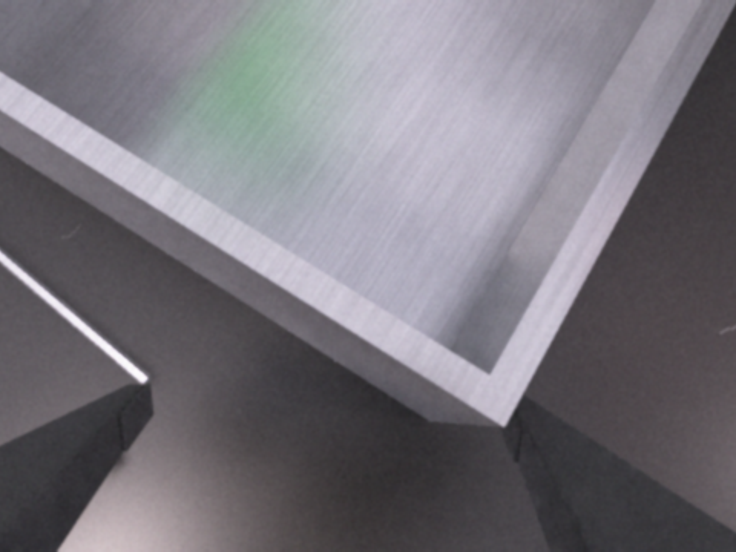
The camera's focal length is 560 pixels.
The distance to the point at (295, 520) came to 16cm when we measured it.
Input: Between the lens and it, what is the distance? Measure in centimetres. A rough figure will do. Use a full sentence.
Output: The range from the camera to the point at (295, 520) is 16cm.
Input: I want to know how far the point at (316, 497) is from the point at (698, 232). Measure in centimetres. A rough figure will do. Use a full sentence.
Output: Measured point to point, the point at (316, 497) and the point at (698, 232) are 15cm apart.
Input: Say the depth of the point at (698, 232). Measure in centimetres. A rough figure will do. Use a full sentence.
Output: The distance from the camera to the point at (698, 232) is 19cm.
